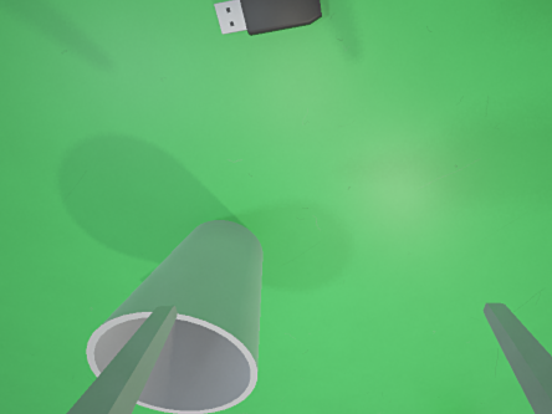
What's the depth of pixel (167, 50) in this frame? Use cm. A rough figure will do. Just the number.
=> 16
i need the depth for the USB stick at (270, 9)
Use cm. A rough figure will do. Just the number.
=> 14
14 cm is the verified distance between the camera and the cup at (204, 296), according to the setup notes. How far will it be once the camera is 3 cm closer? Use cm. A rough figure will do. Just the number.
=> 11
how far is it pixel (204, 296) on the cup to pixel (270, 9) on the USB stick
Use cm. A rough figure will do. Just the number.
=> 13
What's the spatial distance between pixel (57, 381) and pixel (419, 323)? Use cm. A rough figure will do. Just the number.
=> 33
